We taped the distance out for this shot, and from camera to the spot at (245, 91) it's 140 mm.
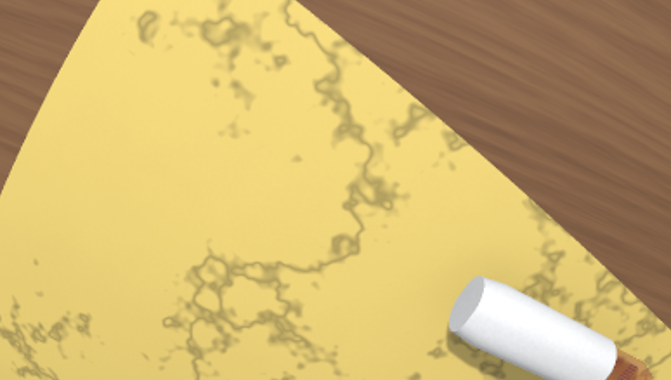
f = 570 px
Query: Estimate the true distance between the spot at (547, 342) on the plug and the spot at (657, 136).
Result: Around 64 mm.
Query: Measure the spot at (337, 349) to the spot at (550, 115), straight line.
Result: Around 91 mm.
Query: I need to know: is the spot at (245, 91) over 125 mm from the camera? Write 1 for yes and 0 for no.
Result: 1
